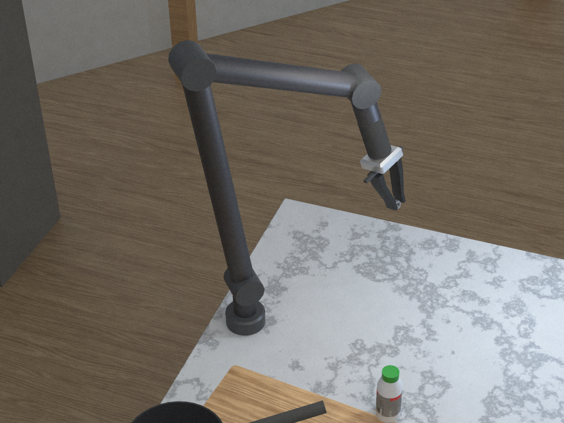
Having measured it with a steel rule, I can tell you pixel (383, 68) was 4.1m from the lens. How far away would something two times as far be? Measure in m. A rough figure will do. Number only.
8.2
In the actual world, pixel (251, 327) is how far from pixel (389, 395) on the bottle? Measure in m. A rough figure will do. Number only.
0.3
